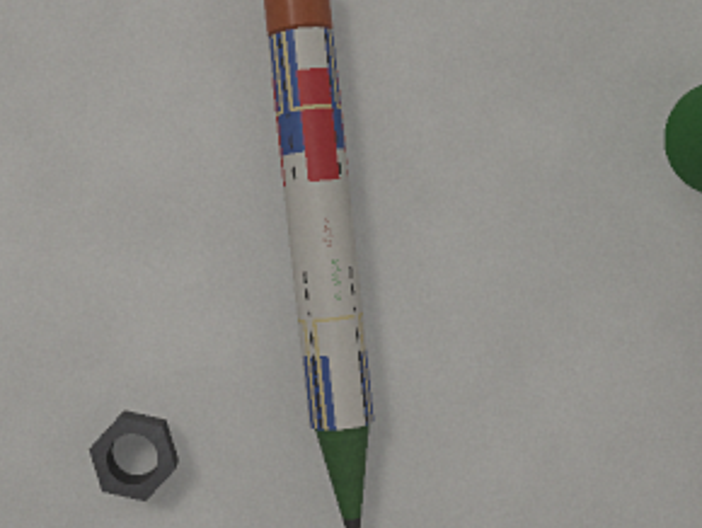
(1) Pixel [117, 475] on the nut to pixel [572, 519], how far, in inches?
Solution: Roughly 4.7 inches.
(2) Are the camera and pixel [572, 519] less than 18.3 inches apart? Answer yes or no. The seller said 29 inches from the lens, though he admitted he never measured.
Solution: Yes.
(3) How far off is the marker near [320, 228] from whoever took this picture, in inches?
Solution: Roughly 8.6 inches.
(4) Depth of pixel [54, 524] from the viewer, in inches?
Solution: Roughly 9 inches.
